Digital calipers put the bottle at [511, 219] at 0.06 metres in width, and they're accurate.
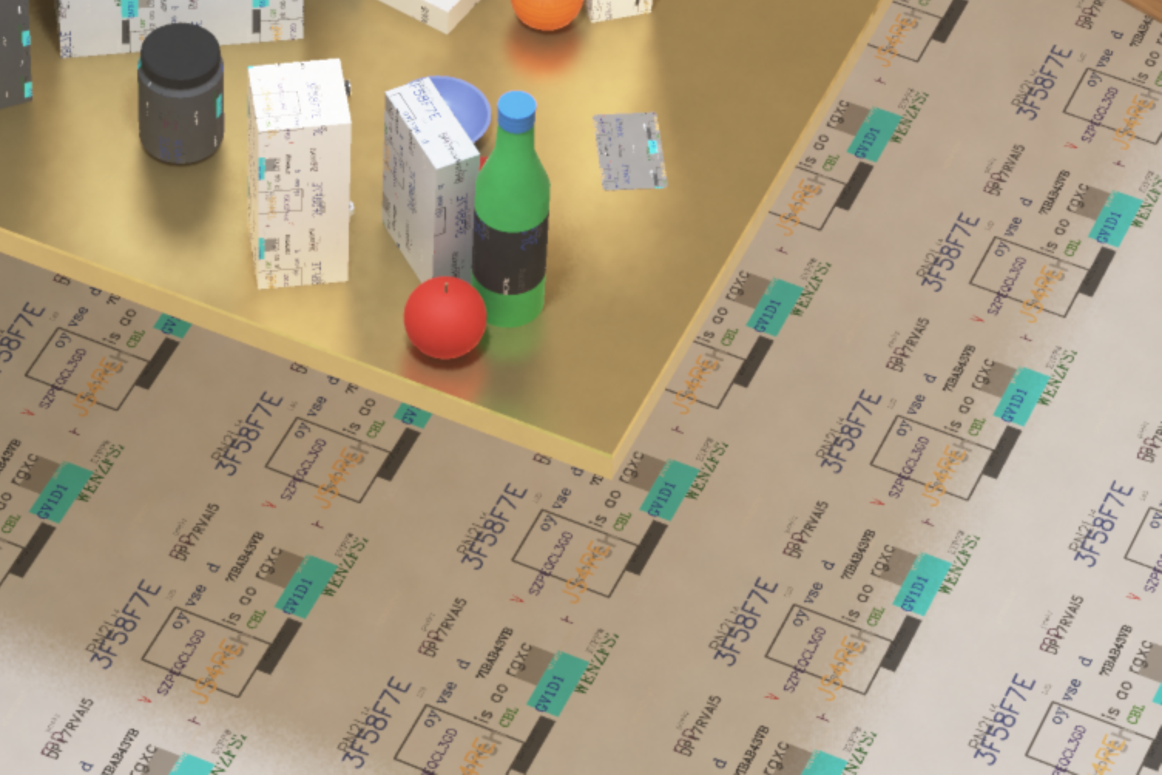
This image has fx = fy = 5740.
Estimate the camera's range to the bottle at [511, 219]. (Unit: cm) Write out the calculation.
Physical size = 6.0 cm (your figure)
Edge pixels: (474, 207), (548, 211)
Size in pixels = √((548 − 474)² + (211 − 207)²) = 74 px
Depth = focal length × physical size / size in pixels = 5740 × 6.0 / 74 = 465.4 cm
